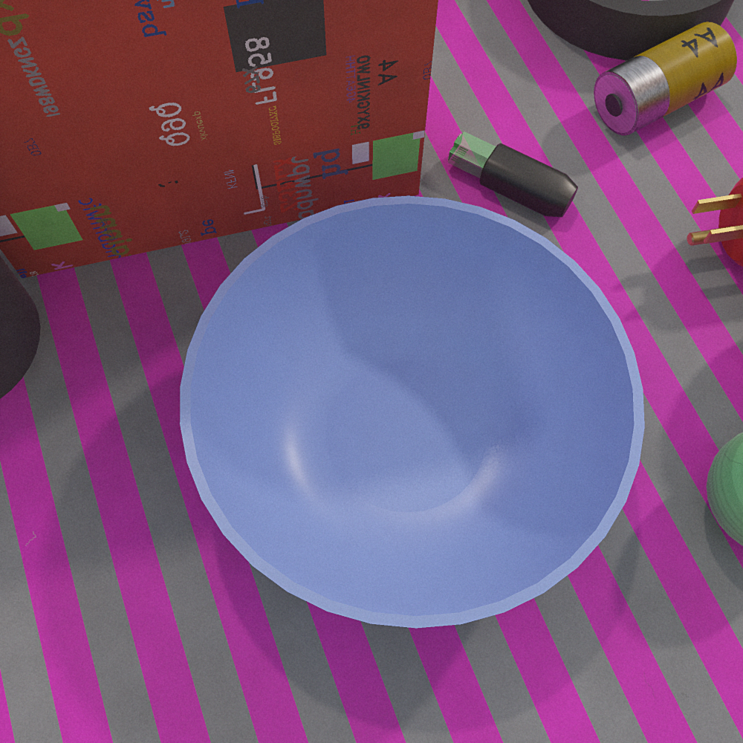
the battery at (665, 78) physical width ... 2.5 cm
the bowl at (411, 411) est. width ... 13.4 cm
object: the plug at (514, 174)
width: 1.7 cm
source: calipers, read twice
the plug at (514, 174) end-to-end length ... 5.1 cm
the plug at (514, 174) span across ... 1.7 cm
